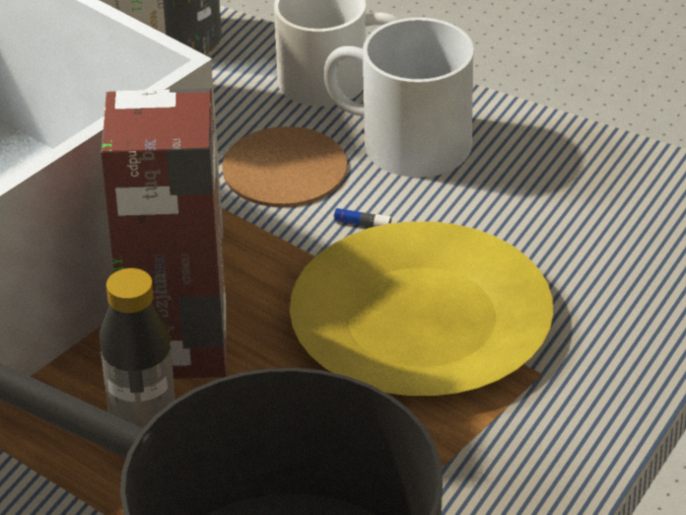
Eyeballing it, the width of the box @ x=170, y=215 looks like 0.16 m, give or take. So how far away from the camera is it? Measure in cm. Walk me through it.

Physical span: about 7.5 cm
Edges: (111, 237), (220, 230)
Span in the image = sqrt((220 - 111)^2 + (237 - 230)^2) = 109 px
Focal length: about 2390 px
Depth = focal length * physical span / span in the image = 2390 * 7.5 / 109 = 164.4 cm
